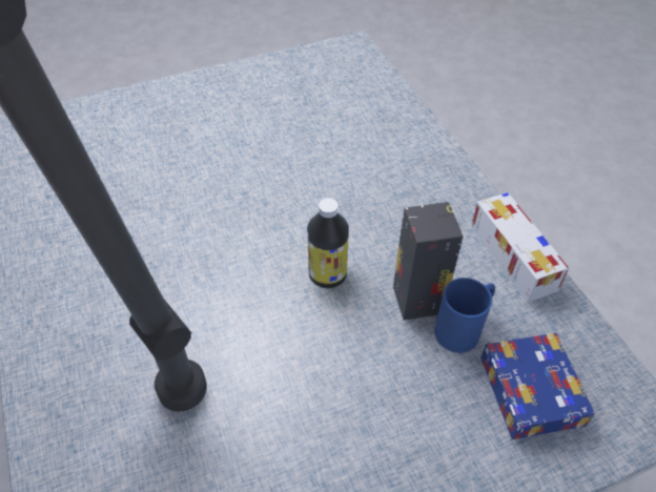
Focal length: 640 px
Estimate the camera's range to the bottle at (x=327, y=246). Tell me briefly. Roughly 1036 mm.
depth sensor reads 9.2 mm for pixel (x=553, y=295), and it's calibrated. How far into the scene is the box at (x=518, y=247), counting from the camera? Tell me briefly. Depth: 1098 mm.
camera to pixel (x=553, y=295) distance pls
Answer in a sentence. I think there's been a mix-up: it looks like 1117 mm, not 9.2 mm.
